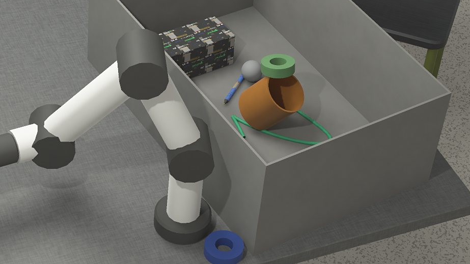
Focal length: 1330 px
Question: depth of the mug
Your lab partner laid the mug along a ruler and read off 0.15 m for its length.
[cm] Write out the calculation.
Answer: Real size ≈ 15.0 cm (from the question)
Edge pixels: (243, 117), (299, 82)
Apparent size = √((299 − 243)² + (117 − 82)²) = 66 px
Depth = focal length × real size ÷ apparent size = 1330 × 15.0 ÷ 66 = 302.3 cm
